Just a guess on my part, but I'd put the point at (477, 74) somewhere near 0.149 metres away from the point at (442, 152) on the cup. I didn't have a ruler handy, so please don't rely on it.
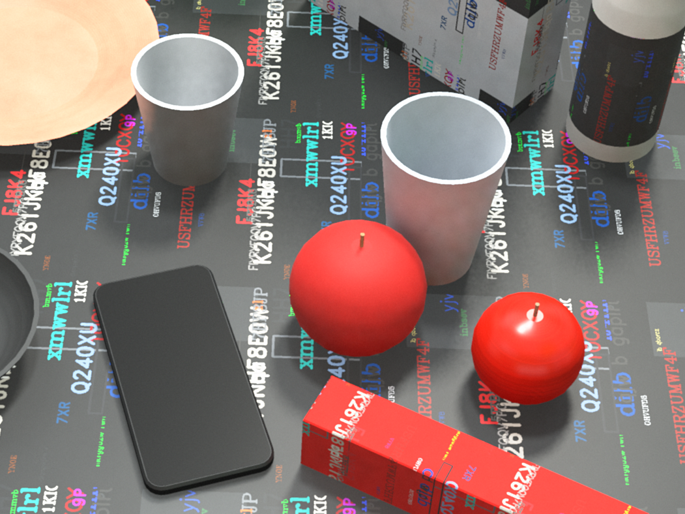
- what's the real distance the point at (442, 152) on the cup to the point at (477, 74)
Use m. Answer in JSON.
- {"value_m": 0.122}
